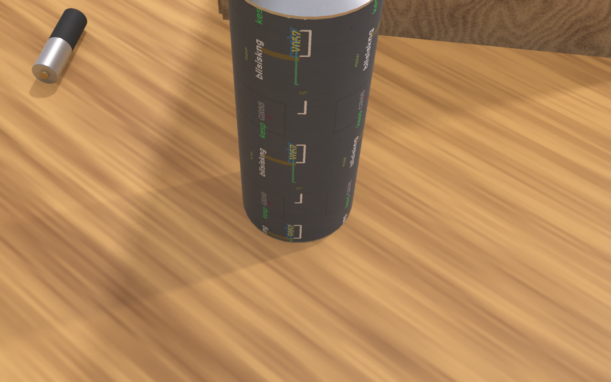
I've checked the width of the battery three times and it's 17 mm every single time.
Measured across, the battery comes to 17 mm.
